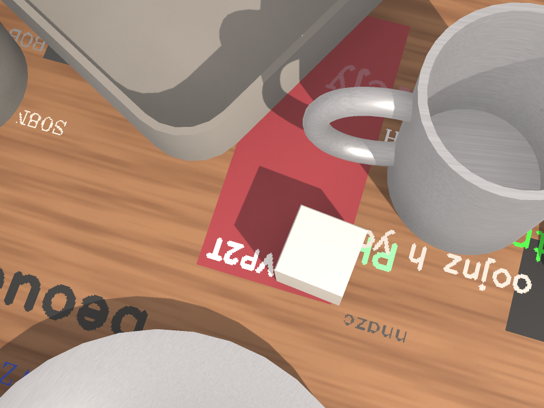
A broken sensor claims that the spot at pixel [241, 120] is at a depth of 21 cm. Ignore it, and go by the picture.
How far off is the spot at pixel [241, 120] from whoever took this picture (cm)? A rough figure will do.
About 30 cm
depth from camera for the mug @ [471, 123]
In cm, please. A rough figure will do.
About 31 cm
